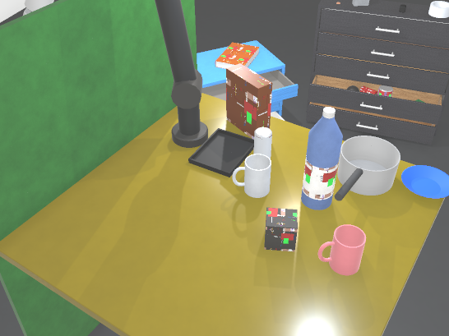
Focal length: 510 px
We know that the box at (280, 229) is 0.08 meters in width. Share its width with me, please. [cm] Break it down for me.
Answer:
True size ≈ 8.0 cm, as given
Answer: 8.0 cm
